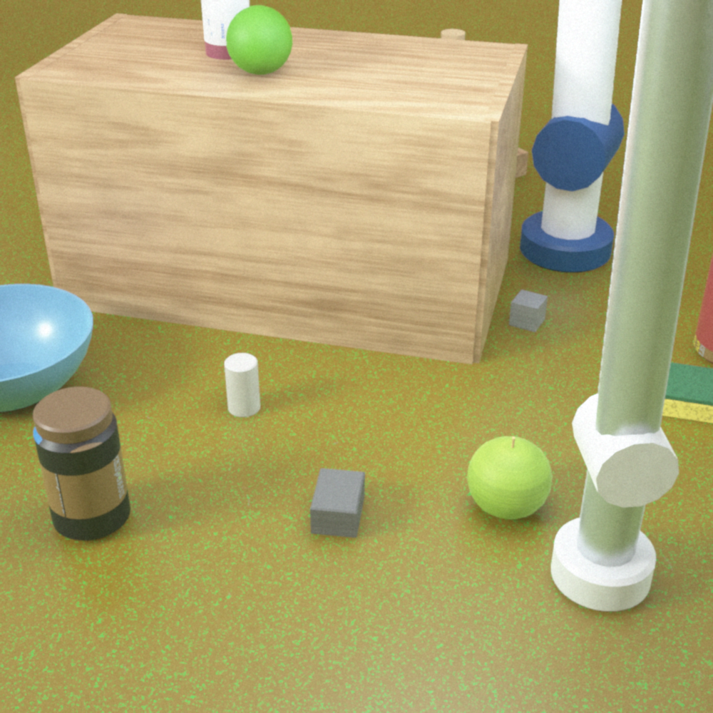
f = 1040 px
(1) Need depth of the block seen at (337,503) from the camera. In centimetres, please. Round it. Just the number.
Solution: 87
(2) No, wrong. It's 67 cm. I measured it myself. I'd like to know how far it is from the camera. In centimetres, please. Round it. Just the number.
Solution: 67
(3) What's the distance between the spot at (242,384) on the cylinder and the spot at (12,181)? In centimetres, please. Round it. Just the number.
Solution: 52
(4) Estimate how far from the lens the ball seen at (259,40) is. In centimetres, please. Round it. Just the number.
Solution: 78
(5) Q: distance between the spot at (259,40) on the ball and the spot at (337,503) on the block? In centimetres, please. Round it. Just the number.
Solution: 35
